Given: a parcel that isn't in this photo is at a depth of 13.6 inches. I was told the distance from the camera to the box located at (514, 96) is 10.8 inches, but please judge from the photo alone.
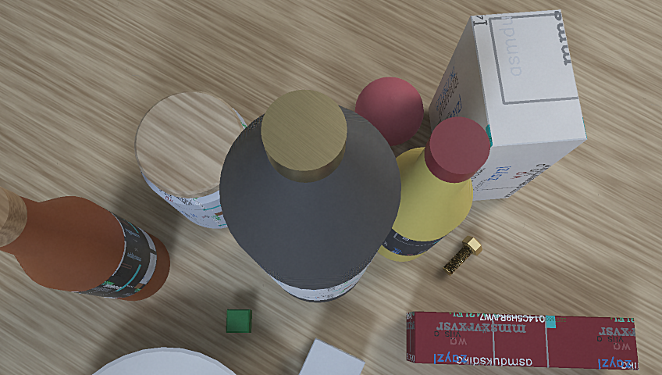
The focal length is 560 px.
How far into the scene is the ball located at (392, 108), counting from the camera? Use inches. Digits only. 18.4
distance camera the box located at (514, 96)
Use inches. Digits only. 14.2
